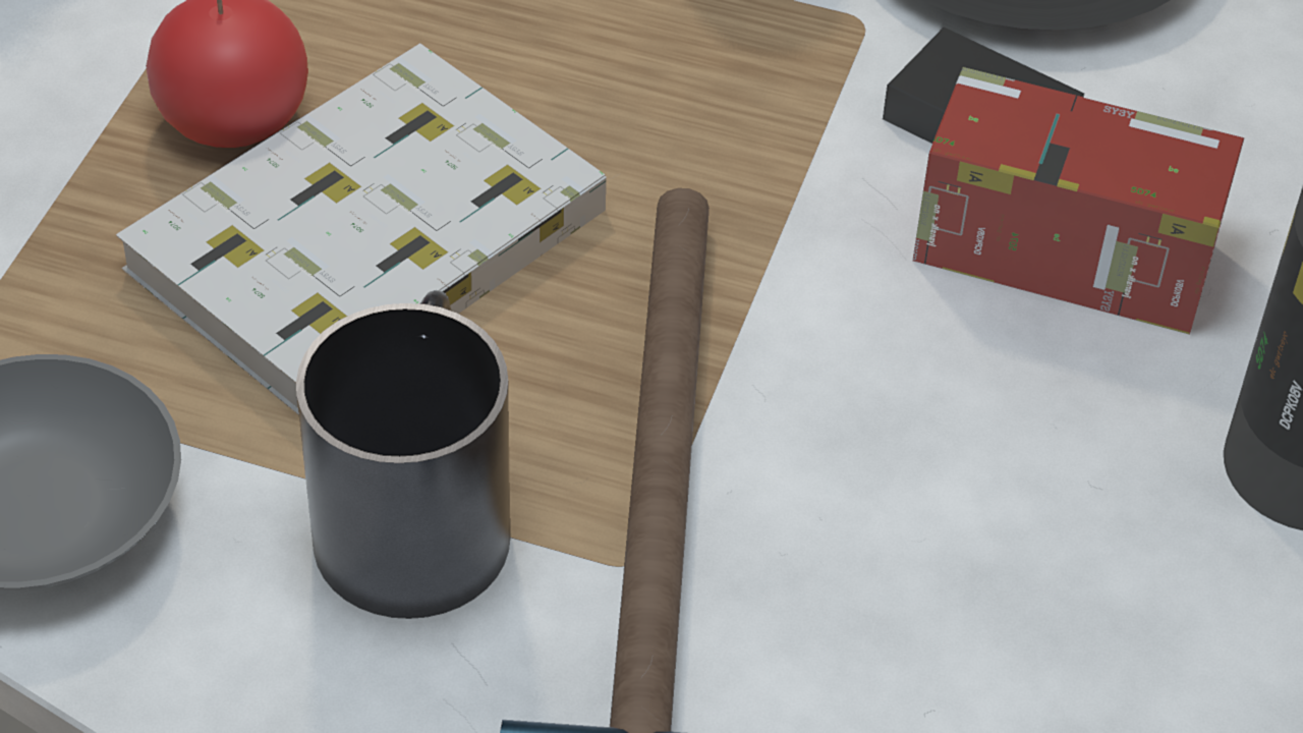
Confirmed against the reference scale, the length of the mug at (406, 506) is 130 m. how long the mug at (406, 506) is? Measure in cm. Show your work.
130 m can't be right, so I'll go by the picture.
Distance from the camera ≈ 109.9 cm
Edges: (393, 305), (426, 617)
Span in the image = √((426 - 393)² + (617 - 305)²) = 314 px
Focal length ≈ 2640 px
Actual span = distance from the camera · span in the image / focal length = 109.9 · 314 / 2640 = 13.1 cm
